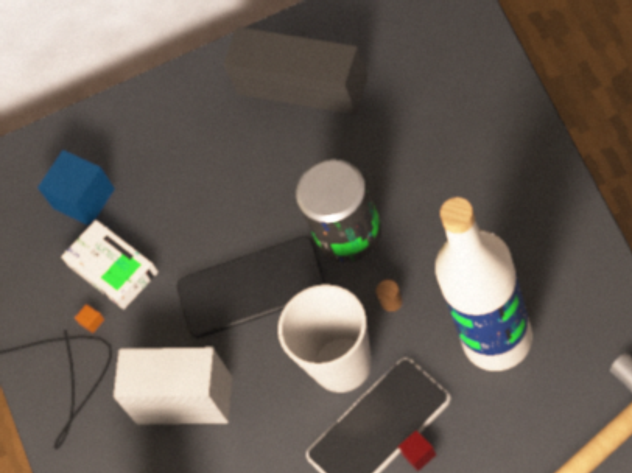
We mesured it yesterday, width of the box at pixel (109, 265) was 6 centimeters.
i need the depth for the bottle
The camera is 206 centimeters from the bottle.
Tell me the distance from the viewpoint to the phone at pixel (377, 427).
The depth is 223 centimeters.
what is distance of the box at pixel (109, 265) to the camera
The depth is 234 centimeters.
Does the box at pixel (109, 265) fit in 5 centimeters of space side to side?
no
